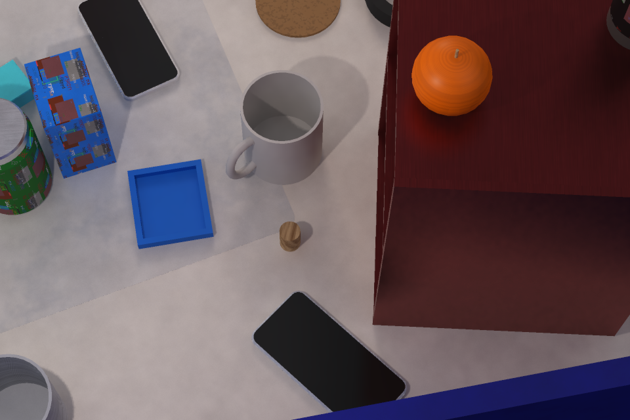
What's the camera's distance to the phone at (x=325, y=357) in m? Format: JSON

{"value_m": 1.32}

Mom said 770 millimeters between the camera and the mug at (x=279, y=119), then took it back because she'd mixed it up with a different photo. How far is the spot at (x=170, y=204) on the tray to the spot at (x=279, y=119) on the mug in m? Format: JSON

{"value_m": 0.159}

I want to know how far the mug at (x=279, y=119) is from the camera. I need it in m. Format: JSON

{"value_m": 1.437}

